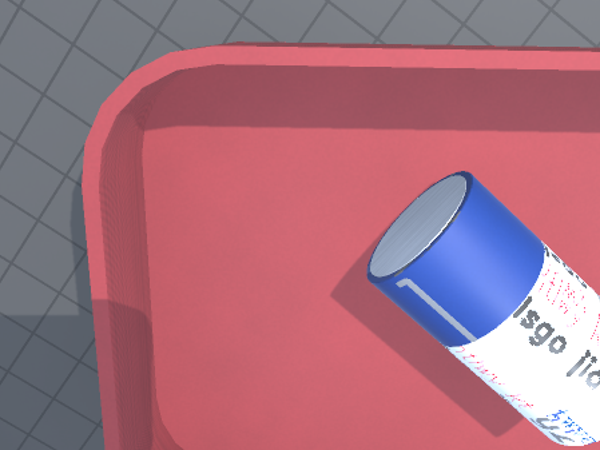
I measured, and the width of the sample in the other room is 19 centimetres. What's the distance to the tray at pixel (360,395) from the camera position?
I'd estimate 18 centimetres.
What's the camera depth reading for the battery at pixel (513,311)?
Its depth is about 14 centimetres.
